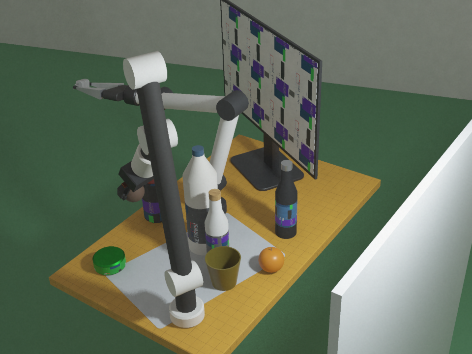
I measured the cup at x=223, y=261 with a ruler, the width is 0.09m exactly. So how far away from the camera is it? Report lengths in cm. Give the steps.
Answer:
Physical size: about 9.0 cm (your figure)
Edges: (207, 268), (239, 268)
Apparent size = 239 - 207 = 32 px
Focal length: about 670 px
Distance = focal length * physical size / apparent size = 670 * 9.0 / 32 = 188.4 cm
